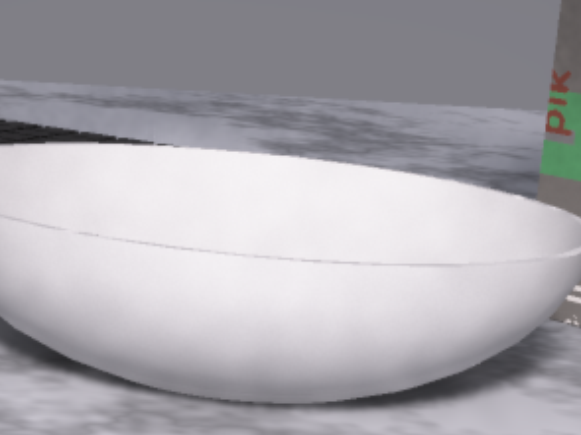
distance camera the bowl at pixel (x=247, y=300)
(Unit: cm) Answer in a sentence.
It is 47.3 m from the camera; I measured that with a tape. It looks closer to 47.3 centimetres, so I'd double-check that 47.3 m.
